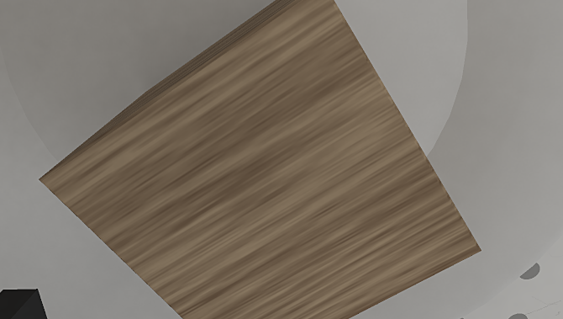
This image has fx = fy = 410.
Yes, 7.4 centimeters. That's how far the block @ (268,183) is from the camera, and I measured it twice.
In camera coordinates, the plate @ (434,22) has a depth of 11.7 centimeters.
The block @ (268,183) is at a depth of 7.4 centimeters.
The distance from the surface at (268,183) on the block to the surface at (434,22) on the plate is 7.8 centimeters.
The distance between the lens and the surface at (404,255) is 8 centimeters.
